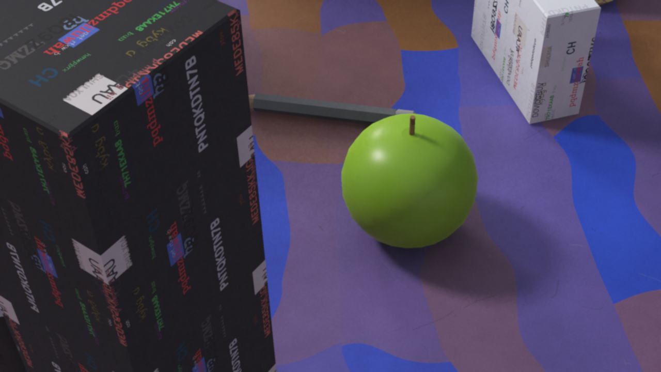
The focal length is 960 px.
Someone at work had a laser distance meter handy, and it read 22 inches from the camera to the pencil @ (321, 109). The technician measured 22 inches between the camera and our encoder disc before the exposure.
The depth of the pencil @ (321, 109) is 22 inches.
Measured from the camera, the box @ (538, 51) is 20.7 inches away.
